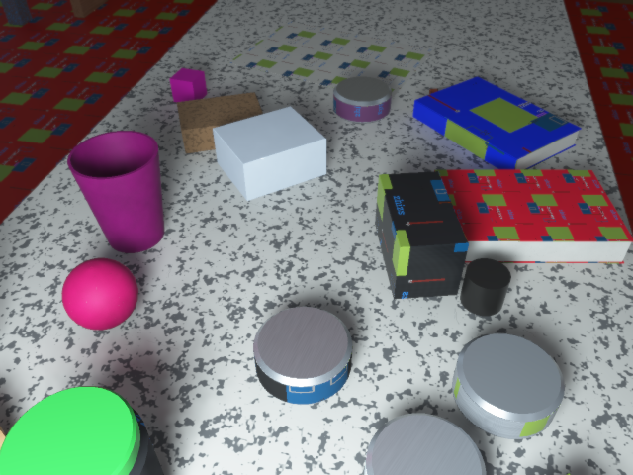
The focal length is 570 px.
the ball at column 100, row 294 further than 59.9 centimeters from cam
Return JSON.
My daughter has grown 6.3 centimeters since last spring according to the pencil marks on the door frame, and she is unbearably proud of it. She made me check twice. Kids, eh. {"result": false}
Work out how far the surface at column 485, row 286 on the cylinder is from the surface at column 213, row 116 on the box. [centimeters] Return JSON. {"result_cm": 43.4}
